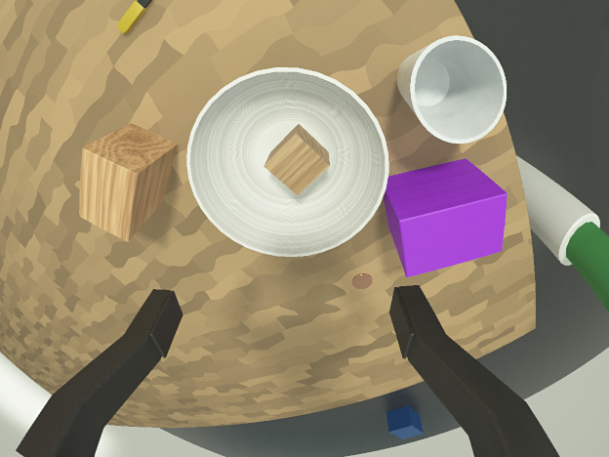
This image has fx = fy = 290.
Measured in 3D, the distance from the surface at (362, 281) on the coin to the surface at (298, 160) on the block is 18.5 cm.
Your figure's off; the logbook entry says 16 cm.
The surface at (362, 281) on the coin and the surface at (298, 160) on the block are 16 cm apart.
